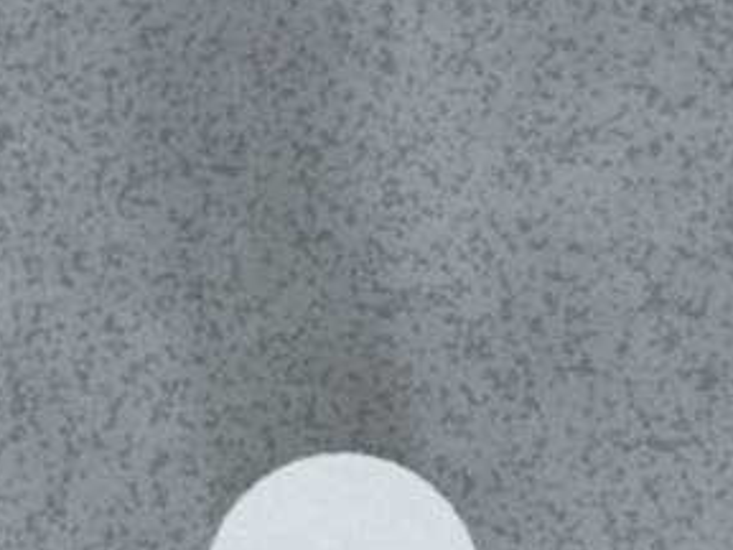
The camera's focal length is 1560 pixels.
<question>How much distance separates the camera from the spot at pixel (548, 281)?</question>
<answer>29.1 cm</answer>
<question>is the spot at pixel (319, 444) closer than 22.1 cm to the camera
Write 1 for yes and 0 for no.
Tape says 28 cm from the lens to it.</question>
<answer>0</answer>
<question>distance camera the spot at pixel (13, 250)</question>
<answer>28.3 cm</answer>
